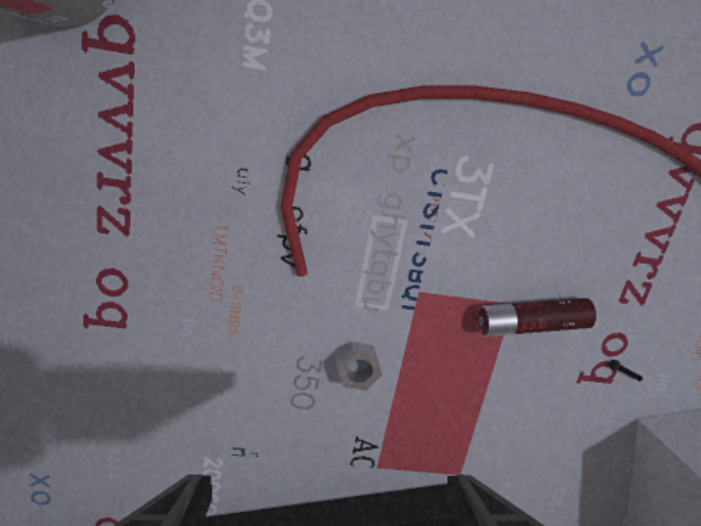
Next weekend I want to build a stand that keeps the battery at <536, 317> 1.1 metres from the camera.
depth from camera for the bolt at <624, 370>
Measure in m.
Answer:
Maybe 0.257 metres.
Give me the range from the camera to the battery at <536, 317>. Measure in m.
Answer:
That's 0.231 metres.
